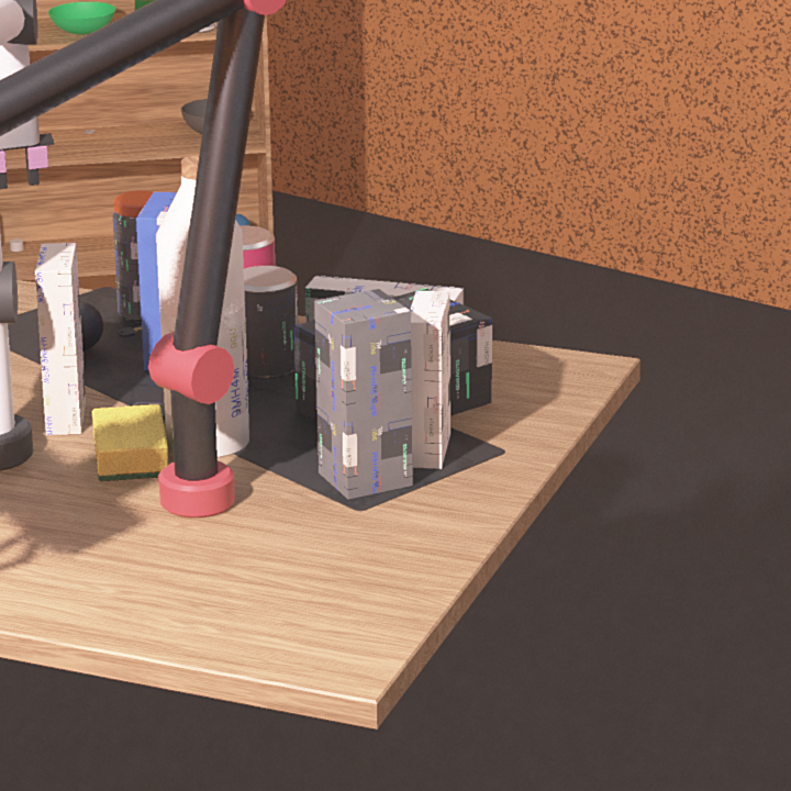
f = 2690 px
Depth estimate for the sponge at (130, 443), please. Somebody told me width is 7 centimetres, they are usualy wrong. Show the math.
Actual size ≈ 7.2 cm
Endpoints: (95, 445), (165, 440)
Size in the image = √((165 − 95)² + (445 − 440)²) = 70 px
Depth = focal length × actual size ÷ size in the image = 2690 × 7.2 ÷ 70 = 276.7 cm
